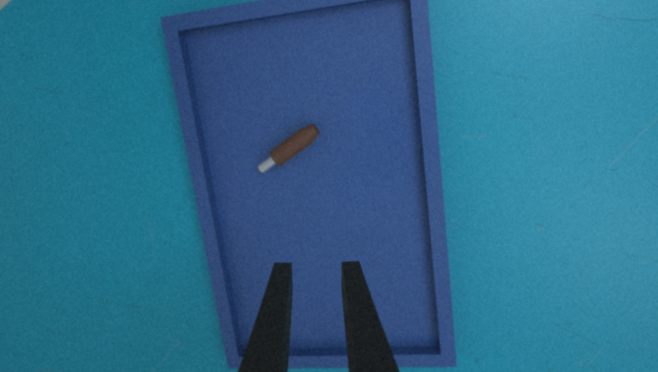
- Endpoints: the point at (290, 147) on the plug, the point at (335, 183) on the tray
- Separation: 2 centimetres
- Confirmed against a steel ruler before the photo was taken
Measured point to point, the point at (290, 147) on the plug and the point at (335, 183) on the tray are 2 centimetres apart.
